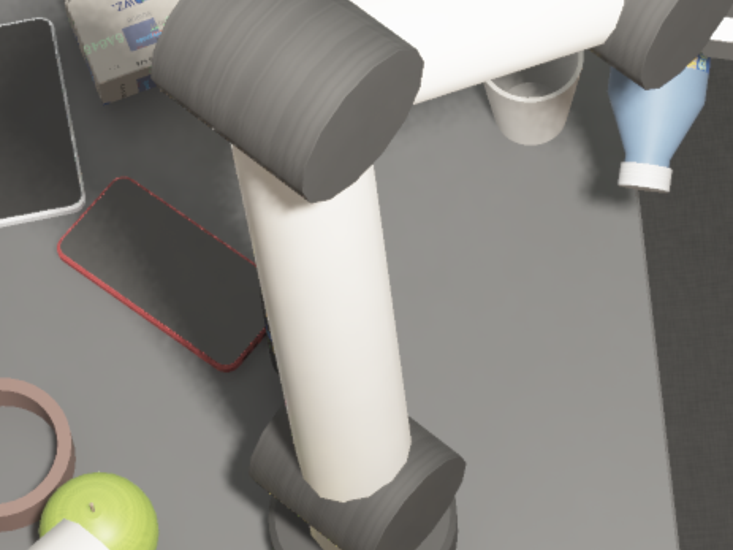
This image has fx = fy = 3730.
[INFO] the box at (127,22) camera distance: 2.41 metres
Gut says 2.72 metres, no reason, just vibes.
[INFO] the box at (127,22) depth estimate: 2.41 metres
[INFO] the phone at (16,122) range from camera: 2.41 metres
